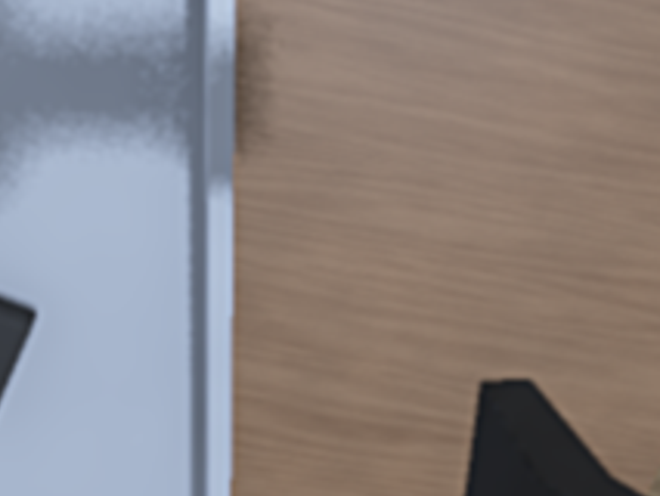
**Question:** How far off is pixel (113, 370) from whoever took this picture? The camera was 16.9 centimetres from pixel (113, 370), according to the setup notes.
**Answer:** 16.9 centimetres

